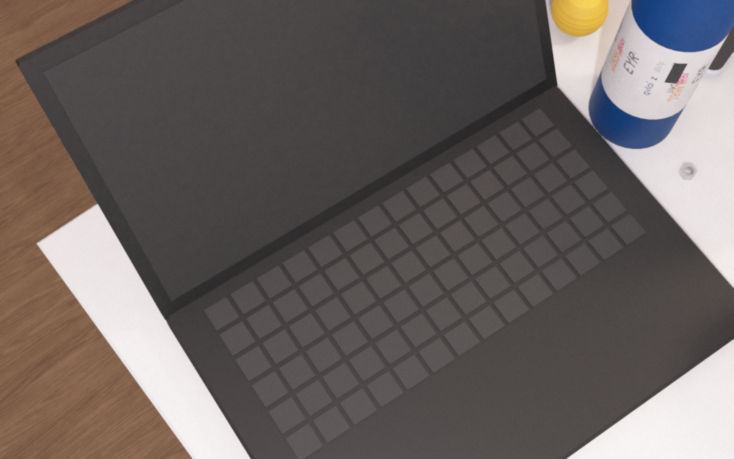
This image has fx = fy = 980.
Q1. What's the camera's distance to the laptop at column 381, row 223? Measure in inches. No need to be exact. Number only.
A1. 25

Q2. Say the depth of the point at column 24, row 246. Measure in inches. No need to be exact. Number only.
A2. 54

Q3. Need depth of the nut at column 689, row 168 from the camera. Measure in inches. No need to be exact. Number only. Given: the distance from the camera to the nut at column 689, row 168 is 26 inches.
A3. 26

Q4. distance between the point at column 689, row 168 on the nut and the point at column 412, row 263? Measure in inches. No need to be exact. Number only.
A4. 8

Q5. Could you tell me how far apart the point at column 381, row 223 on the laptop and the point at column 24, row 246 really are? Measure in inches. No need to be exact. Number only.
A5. 35

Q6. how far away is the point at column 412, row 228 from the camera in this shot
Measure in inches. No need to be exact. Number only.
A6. 25

